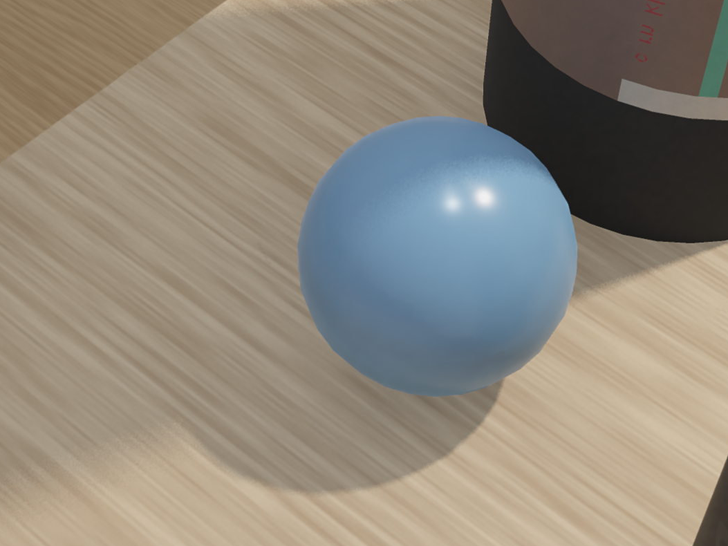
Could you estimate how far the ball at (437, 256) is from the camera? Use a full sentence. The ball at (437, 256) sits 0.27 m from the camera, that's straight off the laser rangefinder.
The camera depth at the ball at (437, 256) is 0.27 m.
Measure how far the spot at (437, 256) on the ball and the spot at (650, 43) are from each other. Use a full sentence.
The spot at (437, 256) on the ball and the spot at (650, 43) are 0.064 m apart.
